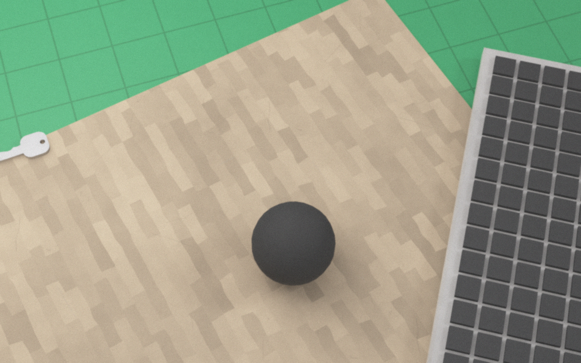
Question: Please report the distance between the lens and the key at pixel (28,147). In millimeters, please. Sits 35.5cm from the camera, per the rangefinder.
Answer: 355 millimeters

